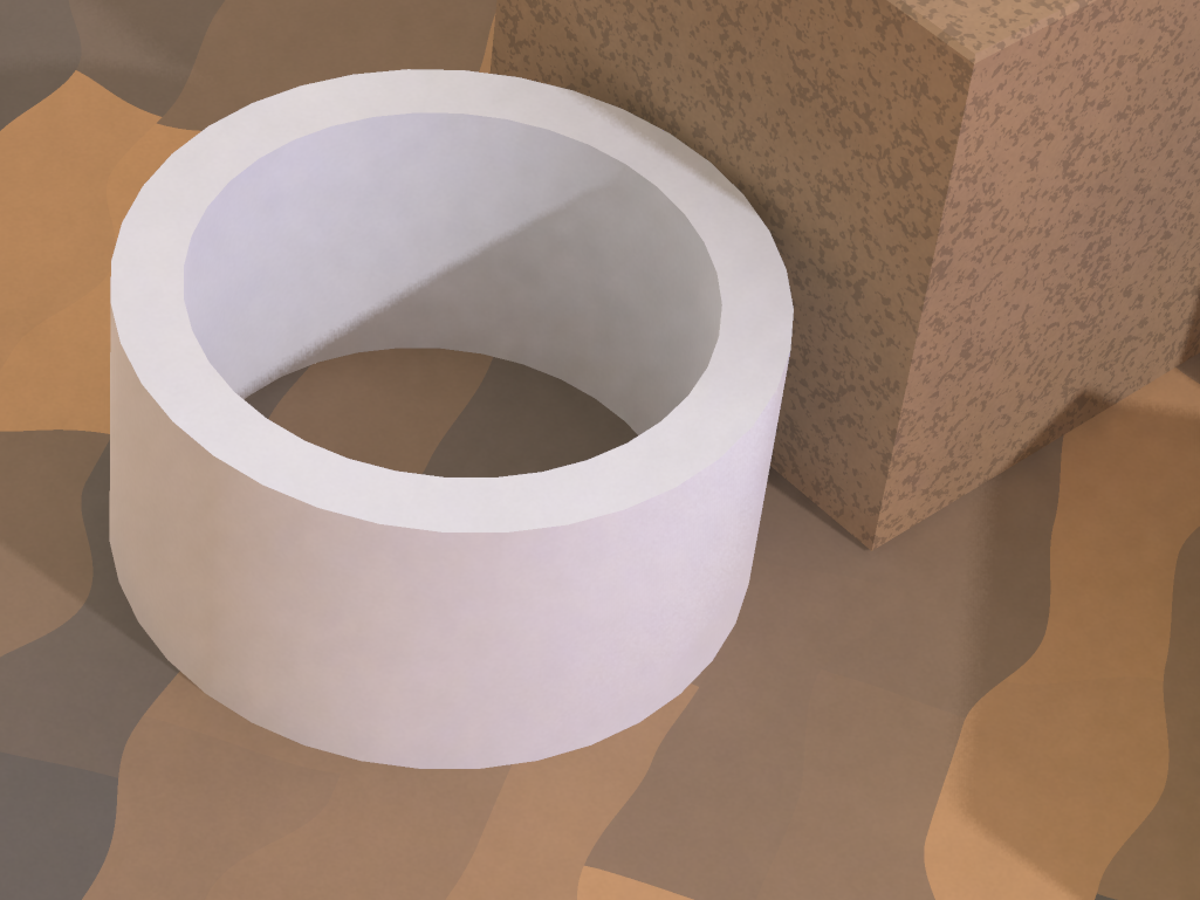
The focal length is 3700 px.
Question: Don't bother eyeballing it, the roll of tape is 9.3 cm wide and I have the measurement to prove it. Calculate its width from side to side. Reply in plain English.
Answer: 9.3 cm wide.

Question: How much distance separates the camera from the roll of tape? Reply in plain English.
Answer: The camera is 48.9 cm from the roll of tape.

